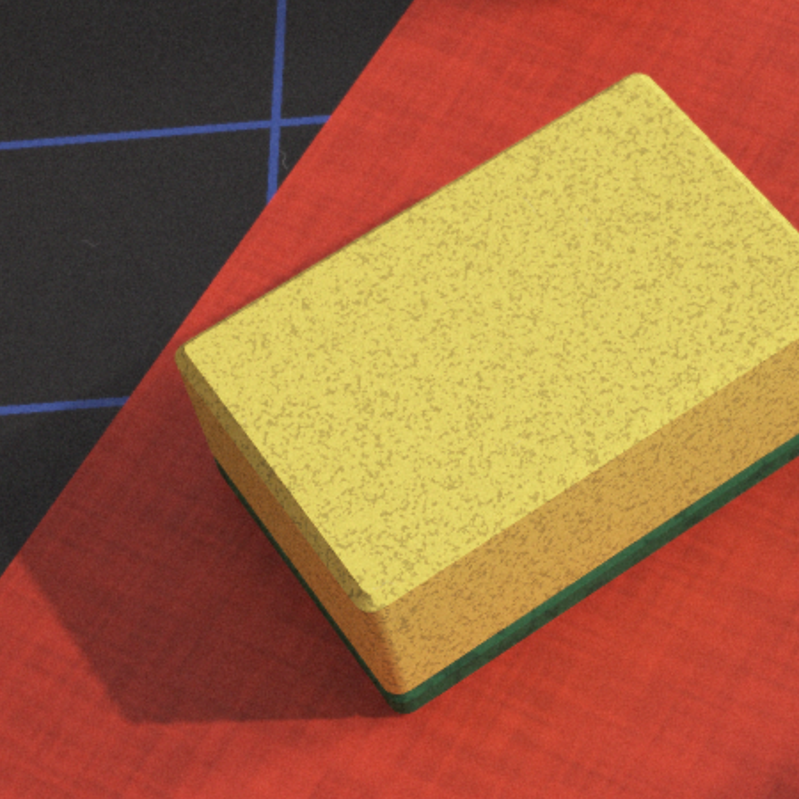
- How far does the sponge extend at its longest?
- about 0.097 m
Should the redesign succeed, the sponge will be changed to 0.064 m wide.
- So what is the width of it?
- about 0.069 m
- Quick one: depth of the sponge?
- about 0.428 m
